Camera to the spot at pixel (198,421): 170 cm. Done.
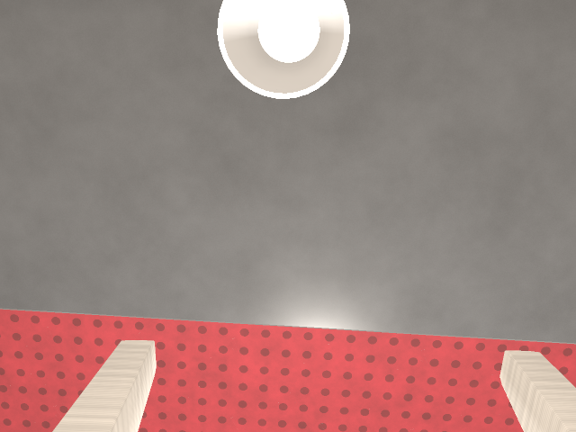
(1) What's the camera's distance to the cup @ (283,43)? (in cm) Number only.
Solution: 43.8
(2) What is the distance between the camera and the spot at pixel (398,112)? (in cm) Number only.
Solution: 45.6
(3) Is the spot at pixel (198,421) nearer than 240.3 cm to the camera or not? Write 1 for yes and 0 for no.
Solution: 1
